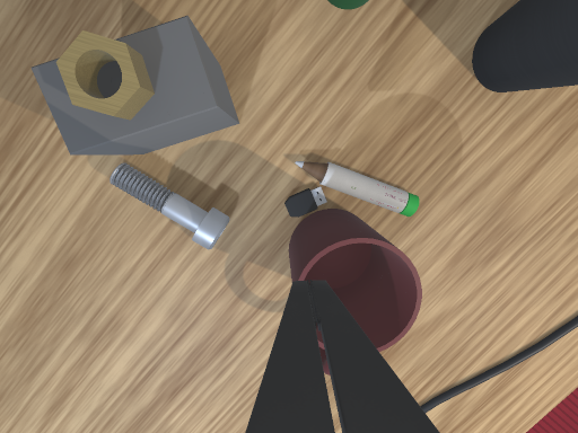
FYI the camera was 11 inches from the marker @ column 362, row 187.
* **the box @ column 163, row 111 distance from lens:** 7.2 inches
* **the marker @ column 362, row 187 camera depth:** 11 inches
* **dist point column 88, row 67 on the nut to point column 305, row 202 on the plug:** 7.4 inches
